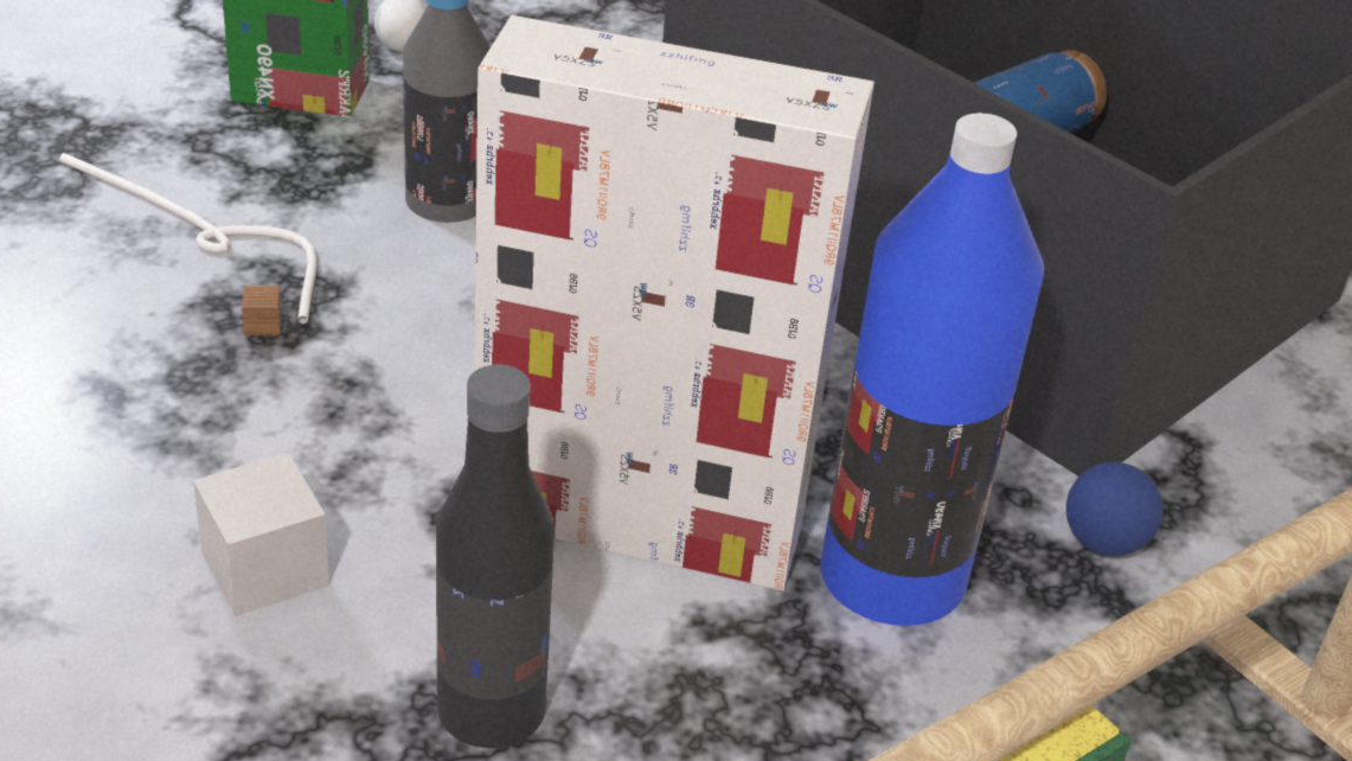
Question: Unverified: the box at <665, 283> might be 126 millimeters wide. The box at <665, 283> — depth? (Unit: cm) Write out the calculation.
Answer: Physical span ≈ 19.6 cm
Edges: (475, 274), (832, 333)
Apparent span = √((832 - 475)² + (333 - 274)²) = 362 px
Focal length ≈ 1980 px
Distance = focal length × physical span / apparent span = 1980 × 19.6 / 362 = 107.2 cm
